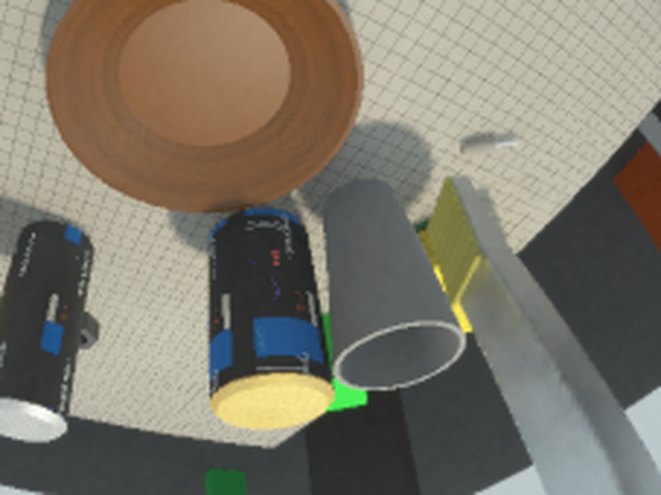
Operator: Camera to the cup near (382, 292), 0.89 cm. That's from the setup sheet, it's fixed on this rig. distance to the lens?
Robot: 0.89 cm can't be right. It looks like about 26.6 cm.
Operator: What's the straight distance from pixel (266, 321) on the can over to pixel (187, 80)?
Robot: 12.9 cm
